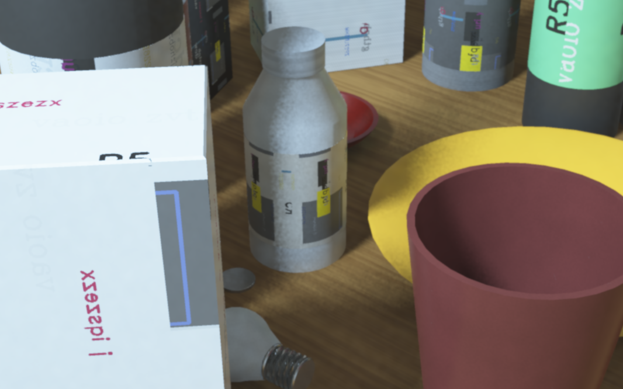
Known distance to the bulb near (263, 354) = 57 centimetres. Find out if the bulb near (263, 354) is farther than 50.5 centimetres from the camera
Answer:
yes
